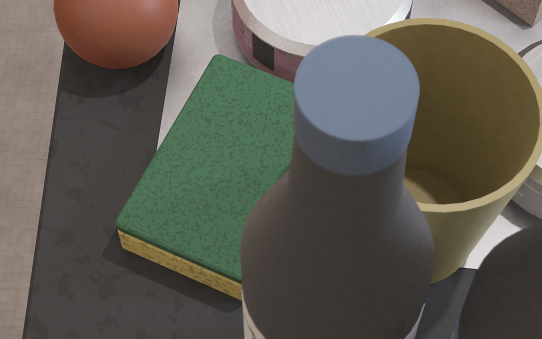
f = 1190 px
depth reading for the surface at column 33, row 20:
133.2 centimeters
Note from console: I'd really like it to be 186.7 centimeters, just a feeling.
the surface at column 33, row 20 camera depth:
133.2 centimeters
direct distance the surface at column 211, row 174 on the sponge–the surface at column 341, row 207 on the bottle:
20.4 centimeters
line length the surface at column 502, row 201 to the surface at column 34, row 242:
83.8 centimeters
